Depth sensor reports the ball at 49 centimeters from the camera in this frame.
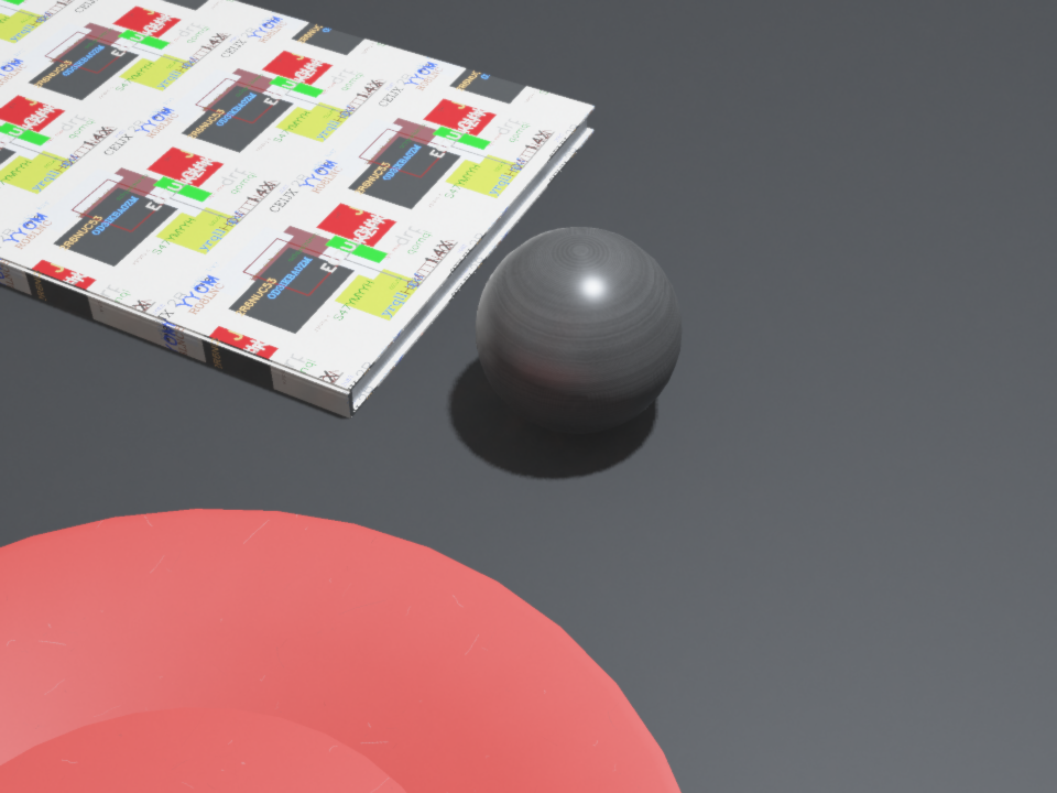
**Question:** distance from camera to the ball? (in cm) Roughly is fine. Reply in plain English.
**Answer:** From what you told me, 49 centimeters.

